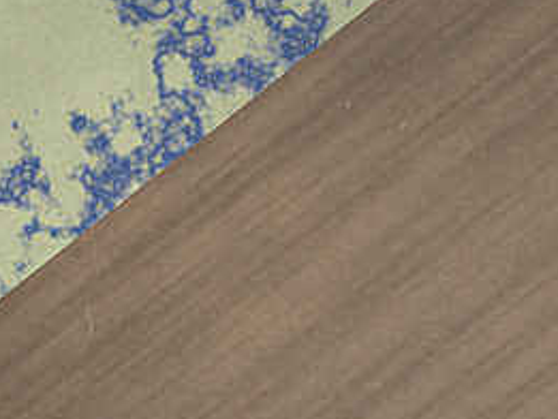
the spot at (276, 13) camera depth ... 308 millimetres
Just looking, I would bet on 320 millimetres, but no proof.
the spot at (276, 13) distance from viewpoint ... 308 millimetres
